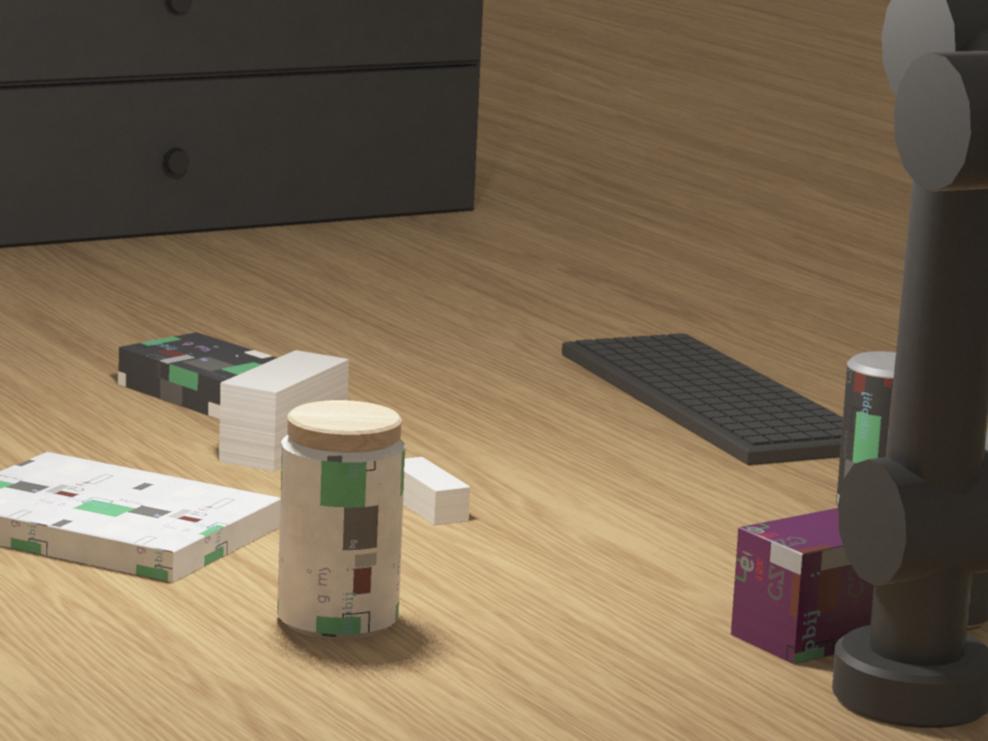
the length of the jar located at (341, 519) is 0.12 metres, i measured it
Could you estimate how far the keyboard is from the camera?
The camera is 1.89 metres from the keyboard.
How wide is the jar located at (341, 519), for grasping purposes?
0.06 metres
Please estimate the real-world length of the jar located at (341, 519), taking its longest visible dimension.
0.12 metres.
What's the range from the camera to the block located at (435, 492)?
Depth: 1.64 metres.
